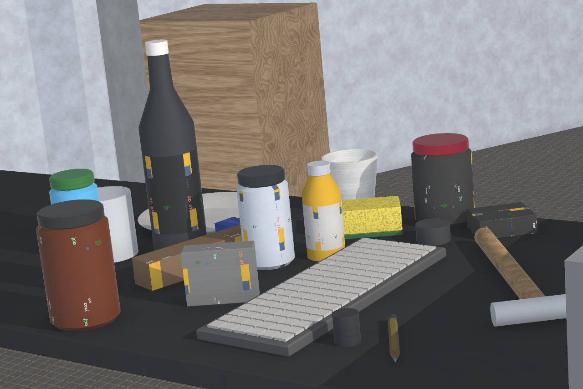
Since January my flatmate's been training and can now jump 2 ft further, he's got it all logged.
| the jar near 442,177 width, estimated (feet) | 0.3 |
